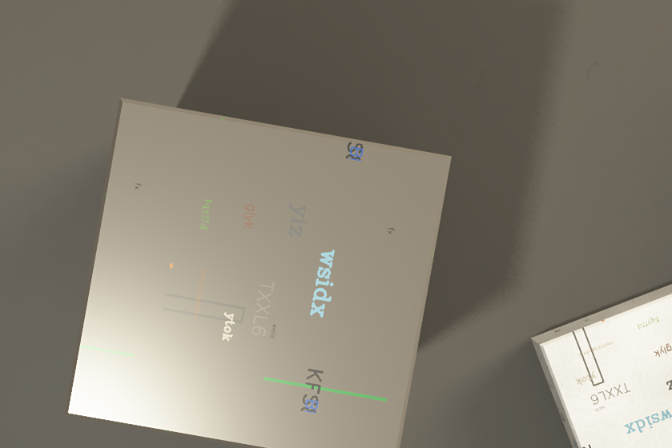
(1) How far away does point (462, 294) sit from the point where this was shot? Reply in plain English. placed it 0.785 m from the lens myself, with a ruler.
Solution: The depth of point (462, 294) is 0.785 m.
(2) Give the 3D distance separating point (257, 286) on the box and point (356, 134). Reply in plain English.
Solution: Point (257, 286) on the box and point (356, 134) are 0.234 m apart.
